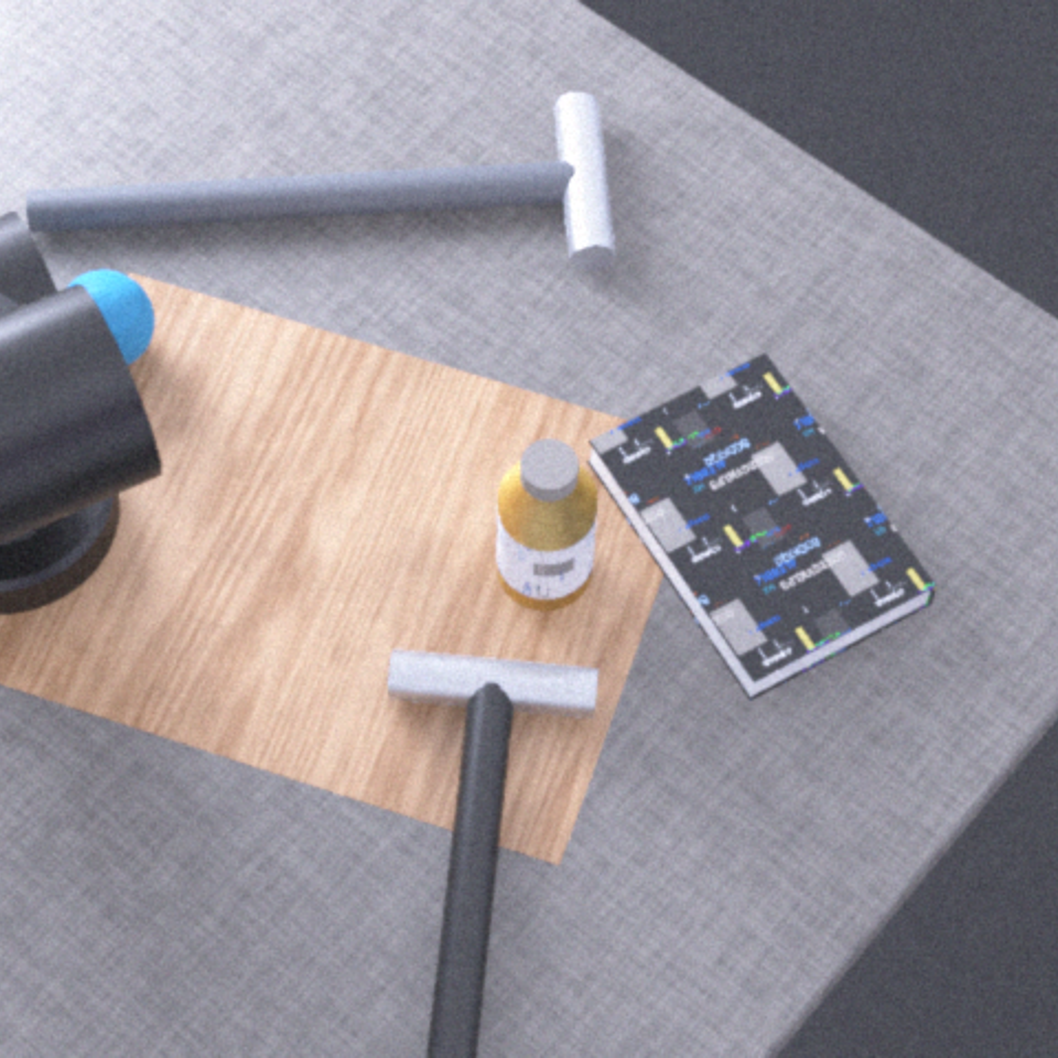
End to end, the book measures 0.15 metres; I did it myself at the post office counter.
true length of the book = 0.15 metres
